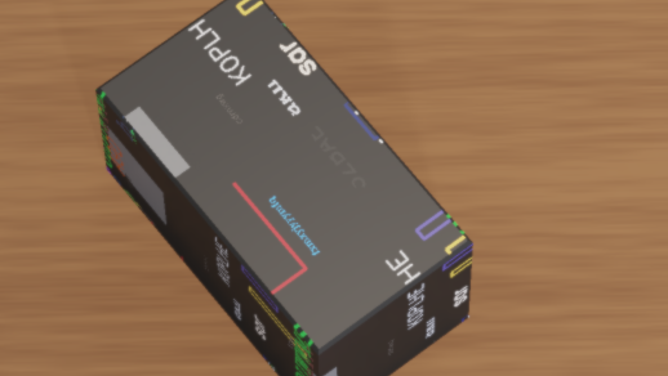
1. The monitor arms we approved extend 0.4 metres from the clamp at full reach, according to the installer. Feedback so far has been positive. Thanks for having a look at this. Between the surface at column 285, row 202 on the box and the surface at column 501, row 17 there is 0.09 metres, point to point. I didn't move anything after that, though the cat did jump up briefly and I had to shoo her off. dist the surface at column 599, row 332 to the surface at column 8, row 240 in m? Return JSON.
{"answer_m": 0.13}
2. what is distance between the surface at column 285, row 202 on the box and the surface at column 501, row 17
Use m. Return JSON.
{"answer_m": 0.09}
